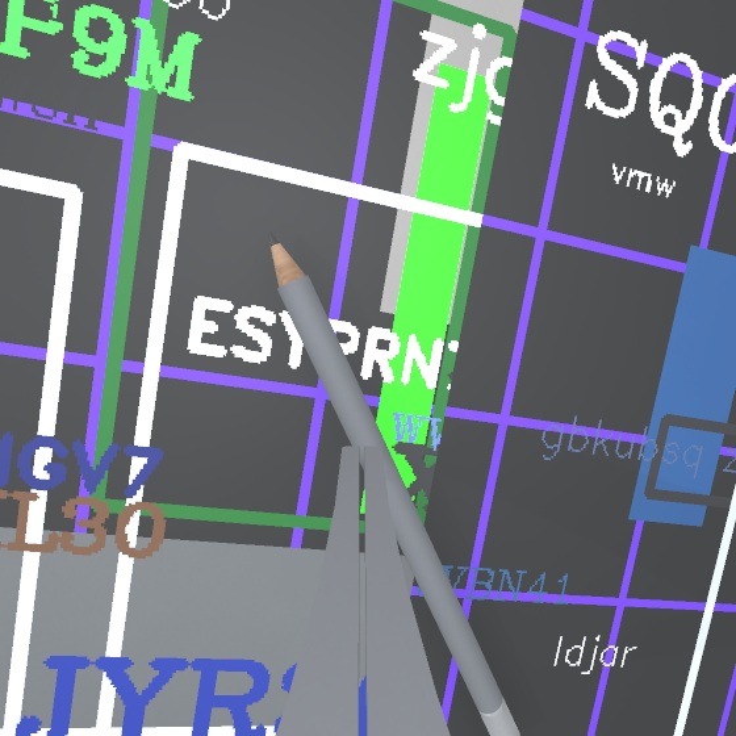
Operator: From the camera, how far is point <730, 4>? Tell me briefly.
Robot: Estimated at 117 millimetres.
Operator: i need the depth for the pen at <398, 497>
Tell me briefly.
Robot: Maybe 107 millimetres.
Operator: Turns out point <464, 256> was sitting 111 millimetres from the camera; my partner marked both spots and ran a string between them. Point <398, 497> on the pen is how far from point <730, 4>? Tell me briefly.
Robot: I get 152 millimetres.
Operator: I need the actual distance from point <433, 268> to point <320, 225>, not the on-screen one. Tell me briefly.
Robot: I get 29 millimetres.
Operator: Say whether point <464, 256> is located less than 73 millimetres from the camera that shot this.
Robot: Nope.
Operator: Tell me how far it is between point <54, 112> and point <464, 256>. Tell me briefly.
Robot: It comes to 93 millimetres.
